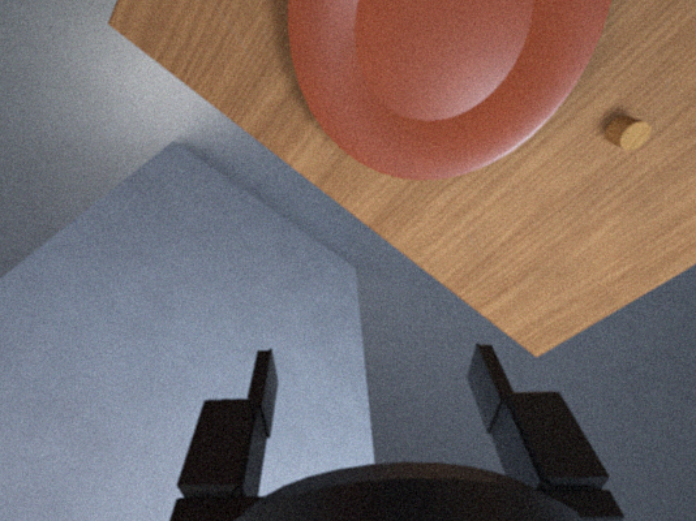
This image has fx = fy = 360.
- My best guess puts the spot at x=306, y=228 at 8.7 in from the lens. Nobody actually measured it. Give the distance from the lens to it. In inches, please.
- I'd say 42.4 in.
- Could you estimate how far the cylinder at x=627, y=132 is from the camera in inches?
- Close to 12.7 in.
